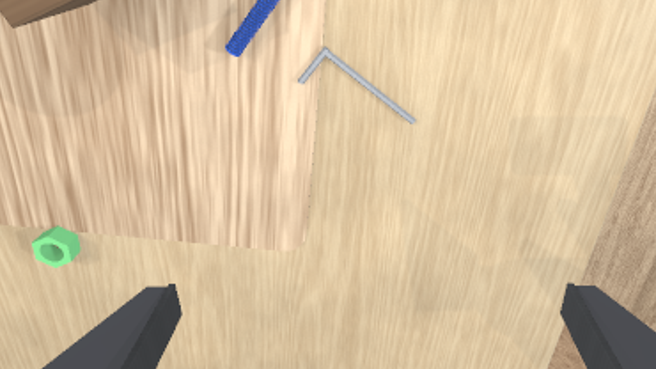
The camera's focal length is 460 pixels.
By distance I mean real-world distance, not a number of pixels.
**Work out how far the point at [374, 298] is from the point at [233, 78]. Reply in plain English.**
They're about 0.159 meters apart.

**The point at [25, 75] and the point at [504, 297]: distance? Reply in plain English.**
approx 0.288 meters

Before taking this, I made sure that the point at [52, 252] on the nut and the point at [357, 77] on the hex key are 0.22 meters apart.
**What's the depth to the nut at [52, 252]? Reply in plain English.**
0.305 meters from the camera.

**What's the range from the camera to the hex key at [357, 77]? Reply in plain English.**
It's 0.234 meters away.

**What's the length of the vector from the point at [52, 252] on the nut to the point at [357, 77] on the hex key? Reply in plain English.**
Using the given value, 0.22 meters.

